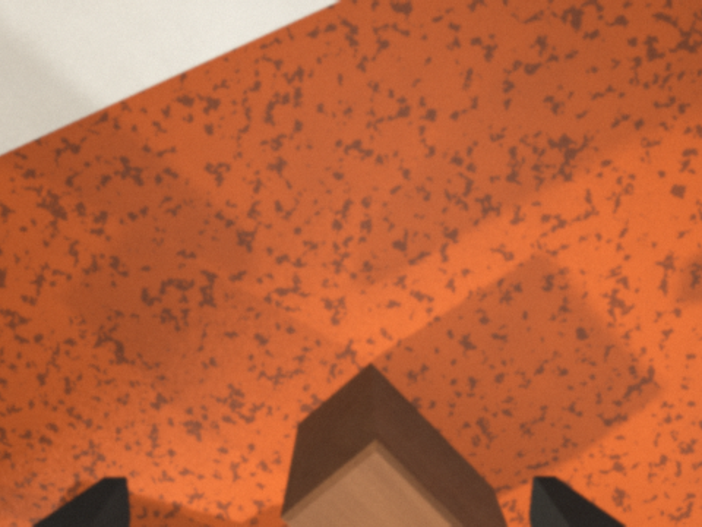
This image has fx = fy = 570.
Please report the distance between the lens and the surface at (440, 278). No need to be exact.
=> 15 centimetres
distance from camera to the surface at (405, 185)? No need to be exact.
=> 15 centimetres
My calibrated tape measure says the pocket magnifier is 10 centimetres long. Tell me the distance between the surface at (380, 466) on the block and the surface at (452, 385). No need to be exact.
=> 5 centimetres
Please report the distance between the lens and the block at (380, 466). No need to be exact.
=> 12 centimetres
